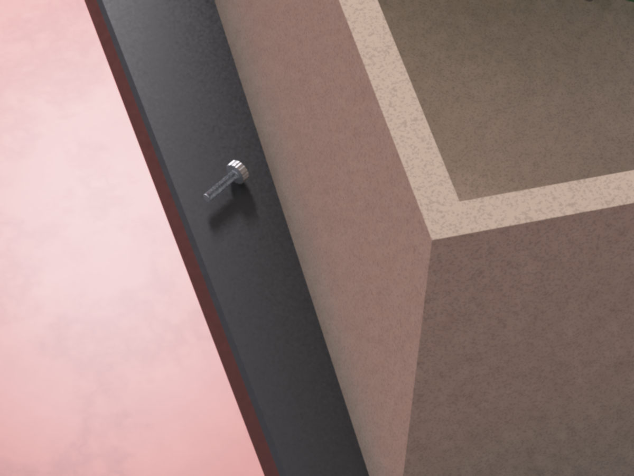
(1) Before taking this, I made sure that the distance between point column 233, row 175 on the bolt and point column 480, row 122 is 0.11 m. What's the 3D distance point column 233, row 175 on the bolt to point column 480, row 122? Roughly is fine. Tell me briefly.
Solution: That's given as 0.11 m.
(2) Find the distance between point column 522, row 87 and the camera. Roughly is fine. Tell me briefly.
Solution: The camera is 0.79 m from point column 522, row 87.
